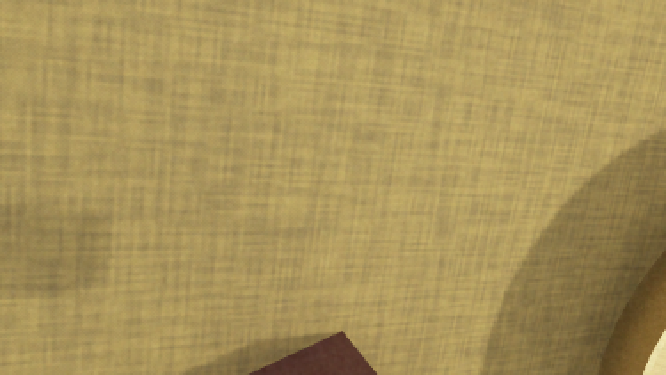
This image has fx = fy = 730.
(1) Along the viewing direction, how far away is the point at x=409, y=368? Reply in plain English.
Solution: It's 22.9 cm away.
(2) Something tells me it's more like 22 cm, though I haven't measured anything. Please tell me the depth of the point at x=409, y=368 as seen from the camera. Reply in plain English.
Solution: Estimated at 22.9 cm.
